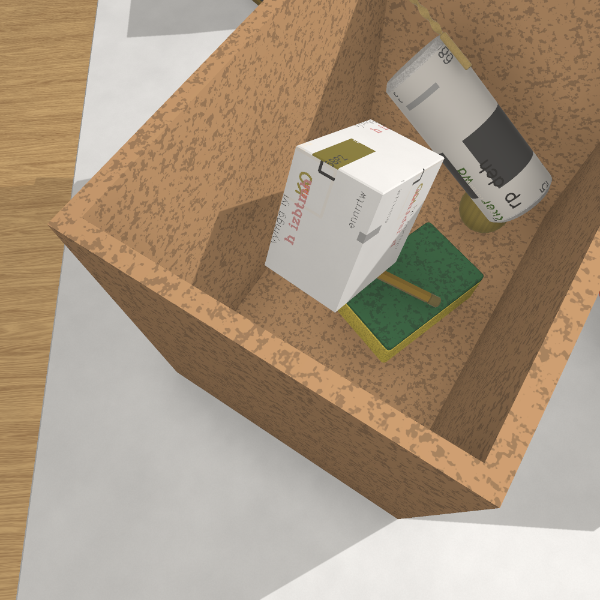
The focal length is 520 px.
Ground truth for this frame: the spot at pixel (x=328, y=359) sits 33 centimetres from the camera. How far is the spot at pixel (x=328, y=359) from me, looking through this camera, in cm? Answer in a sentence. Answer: It's 33 centimetres, as stated.
